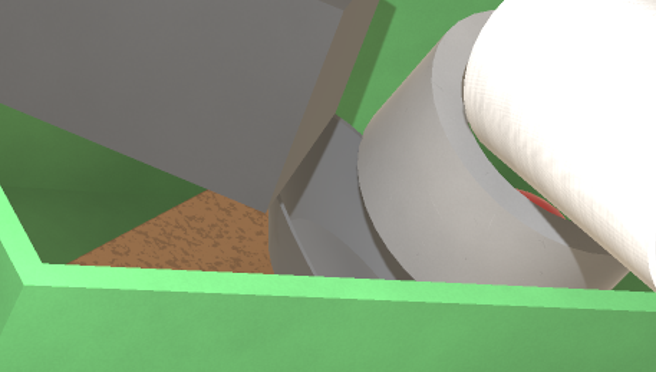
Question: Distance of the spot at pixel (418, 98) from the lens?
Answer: 1029 millimetres

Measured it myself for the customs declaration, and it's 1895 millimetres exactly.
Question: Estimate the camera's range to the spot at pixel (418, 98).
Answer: 1895 millimetres

